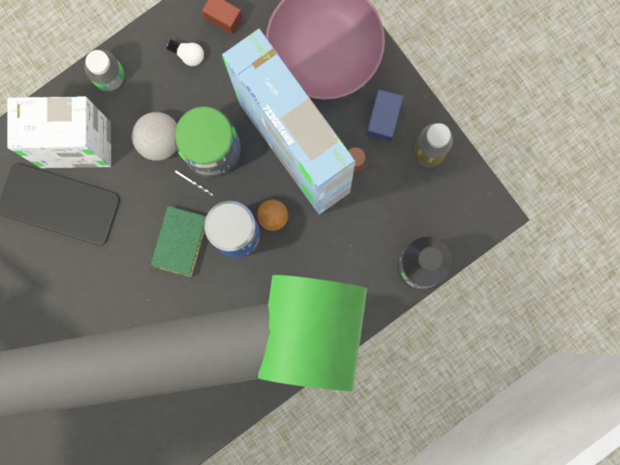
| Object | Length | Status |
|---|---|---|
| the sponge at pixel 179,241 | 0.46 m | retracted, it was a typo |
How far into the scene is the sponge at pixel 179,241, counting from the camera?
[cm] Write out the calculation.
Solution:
Physical size ~ 8.6 cm
Endpoints: (171, 270), (188, 211)
Size in pixels = sqrt((188 - 171)**2 + (270 - 211)**2) = 61 px
Focal length ~ 1130 px
Distance from the camera = focal length * physical size / size in pixels = 1130 * 8.6 / 61 = 159.3 cm
